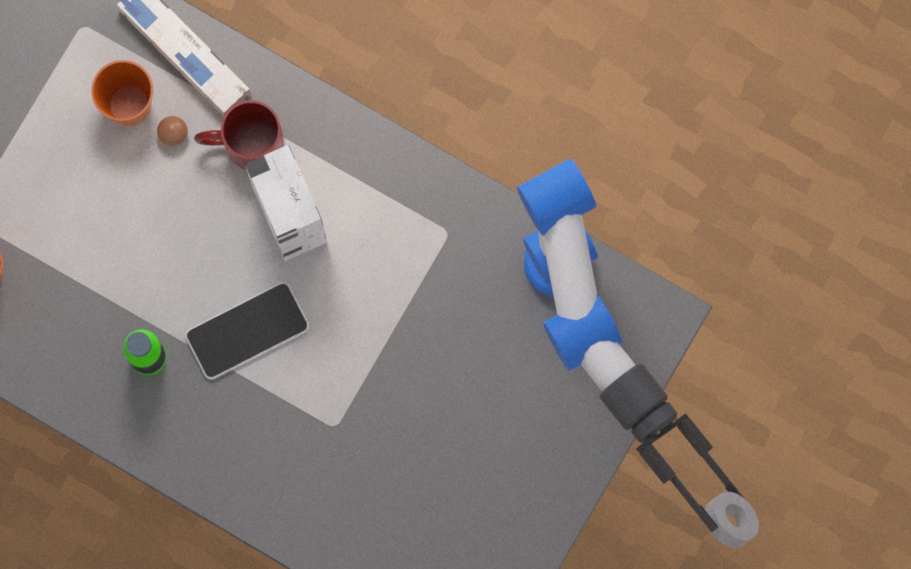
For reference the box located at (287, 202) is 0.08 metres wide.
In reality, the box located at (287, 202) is 0.08 metres wide.
